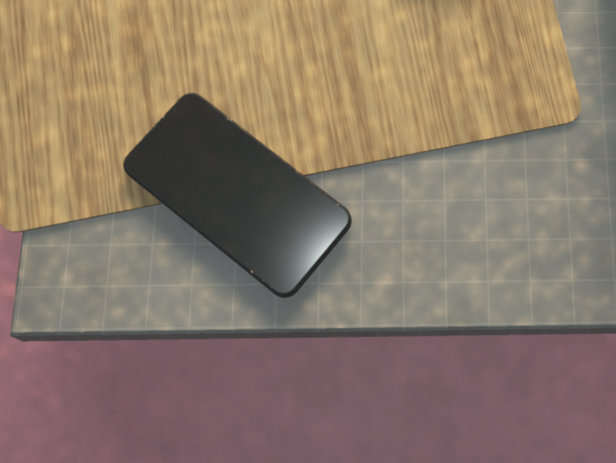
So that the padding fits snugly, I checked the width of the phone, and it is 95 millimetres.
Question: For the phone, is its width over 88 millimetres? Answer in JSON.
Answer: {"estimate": true}

